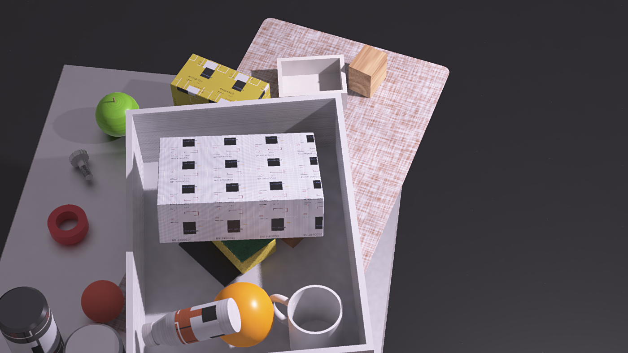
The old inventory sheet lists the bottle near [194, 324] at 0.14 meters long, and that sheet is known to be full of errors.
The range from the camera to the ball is 1.6 meters.
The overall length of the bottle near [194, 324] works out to 0.12 meters.
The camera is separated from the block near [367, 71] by 1.81 meters.
